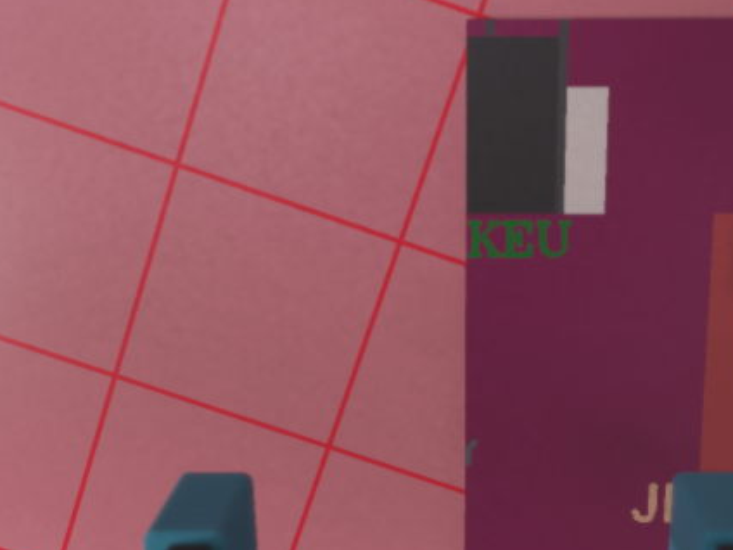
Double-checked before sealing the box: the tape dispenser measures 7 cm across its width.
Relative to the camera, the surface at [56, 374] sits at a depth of 22 cm.
